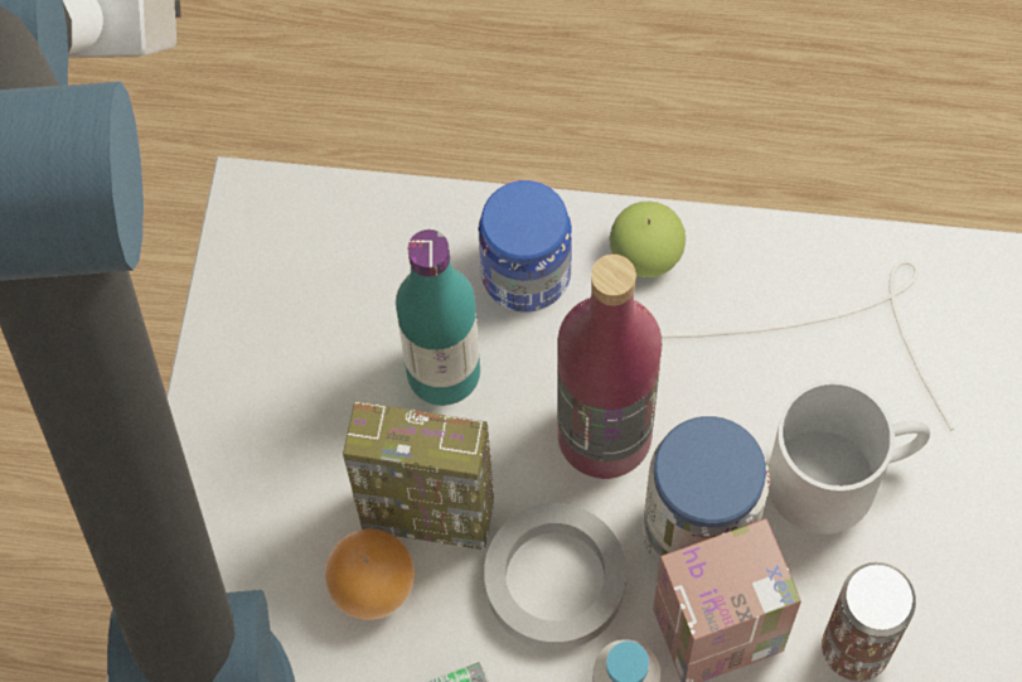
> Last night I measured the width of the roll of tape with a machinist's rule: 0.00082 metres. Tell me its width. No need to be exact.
Roughly 0.1 metres. The 0.00082 metres figure must have the wrong number or unit.
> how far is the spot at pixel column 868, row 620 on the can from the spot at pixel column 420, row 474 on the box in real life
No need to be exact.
Roughly 0.3 metres.
